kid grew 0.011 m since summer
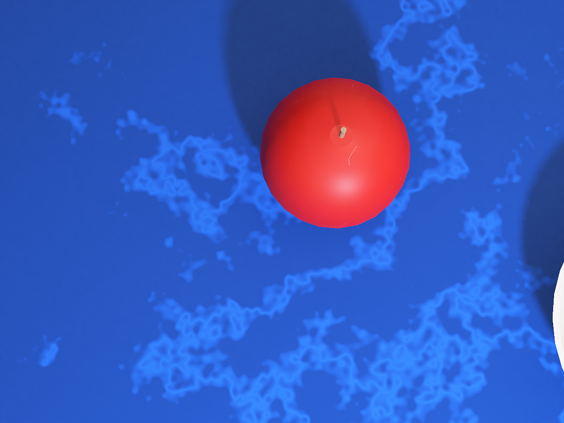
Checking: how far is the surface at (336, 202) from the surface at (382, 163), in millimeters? About 28 millimeters
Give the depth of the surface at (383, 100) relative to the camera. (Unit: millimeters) About 481 millimeters
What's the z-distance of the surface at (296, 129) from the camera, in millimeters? About 469 millimeters
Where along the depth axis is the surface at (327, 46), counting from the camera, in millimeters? About 543 millimeters
